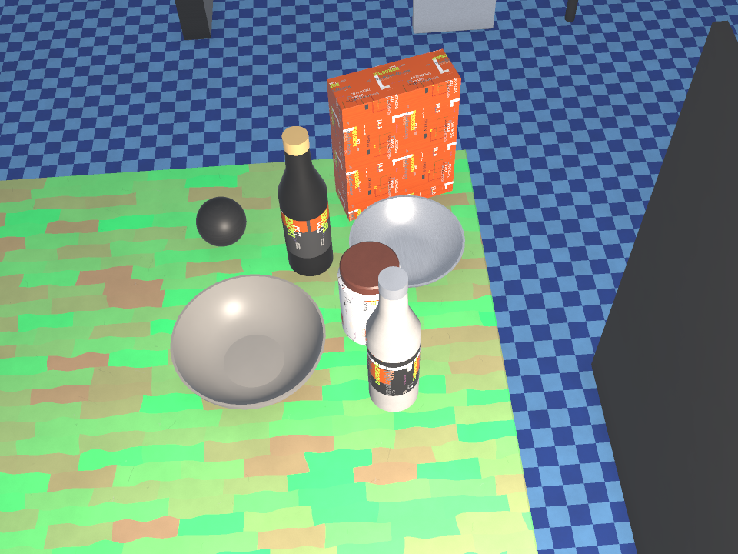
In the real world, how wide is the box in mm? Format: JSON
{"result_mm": 165}
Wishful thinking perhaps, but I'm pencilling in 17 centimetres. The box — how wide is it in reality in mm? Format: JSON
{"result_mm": 165}
